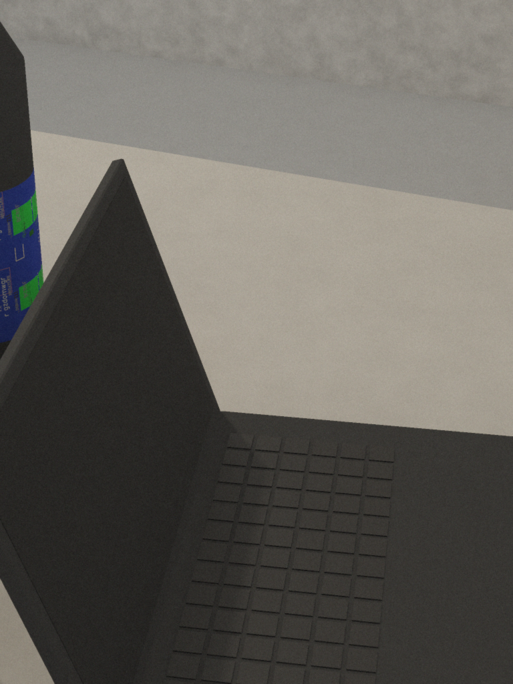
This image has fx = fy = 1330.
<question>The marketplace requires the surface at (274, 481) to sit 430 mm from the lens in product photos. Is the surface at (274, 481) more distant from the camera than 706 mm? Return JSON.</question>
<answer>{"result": true}</answer>
